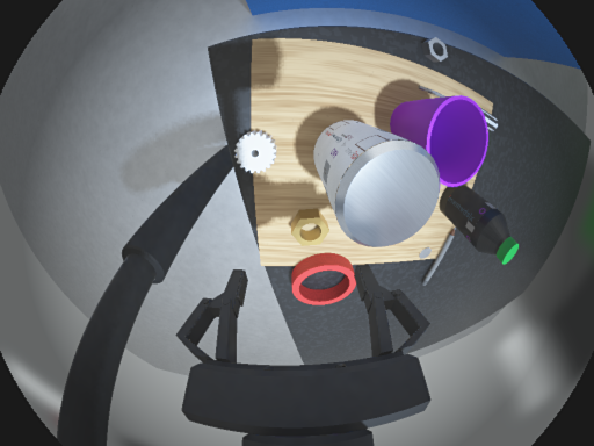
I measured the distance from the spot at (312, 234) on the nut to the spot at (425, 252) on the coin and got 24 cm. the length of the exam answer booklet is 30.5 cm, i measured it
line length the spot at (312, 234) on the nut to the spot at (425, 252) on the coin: 24 cm
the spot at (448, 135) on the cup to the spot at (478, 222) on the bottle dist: 12.3 cm
